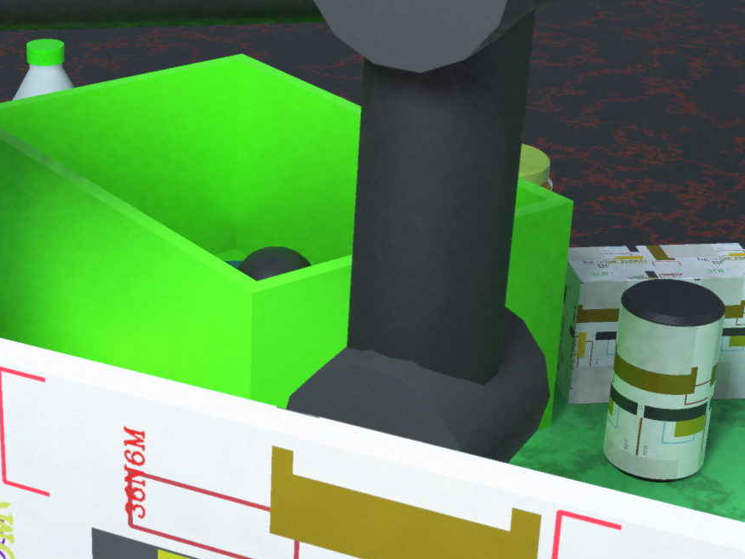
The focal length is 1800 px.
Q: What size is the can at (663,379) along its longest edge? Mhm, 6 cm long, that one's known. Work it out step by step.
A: Actual size = 6.0 cm (as stated)
So the length is 6.0 cm.
